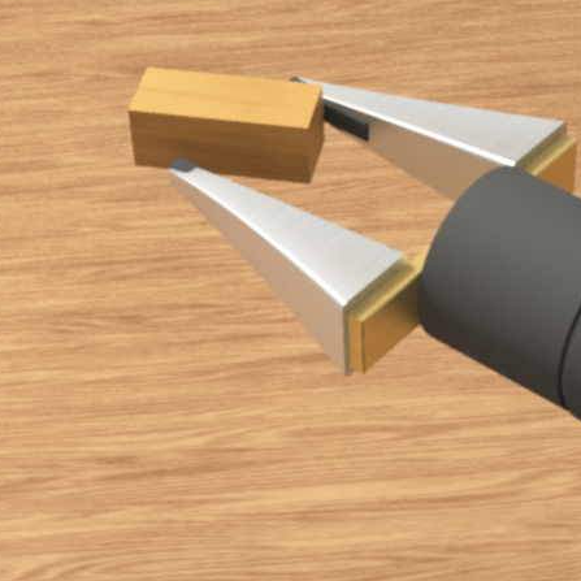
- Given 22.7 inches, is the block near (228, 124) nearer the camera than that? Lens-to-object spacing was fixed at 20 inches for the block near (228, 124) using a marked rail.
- yes
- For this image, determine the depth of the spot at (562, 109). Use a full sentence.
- The z-distance from the camera to the spot at (562, 109) is 68.9 inches.
